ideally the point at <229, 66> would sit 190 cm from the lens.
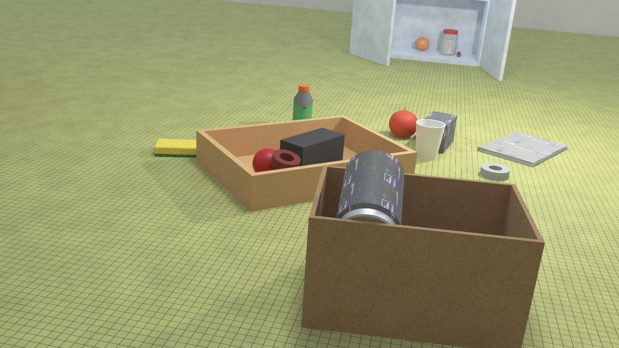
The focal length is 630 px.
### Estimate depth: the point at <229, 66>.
244 cm.

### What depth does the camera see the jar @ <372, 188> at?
85.2 cm.

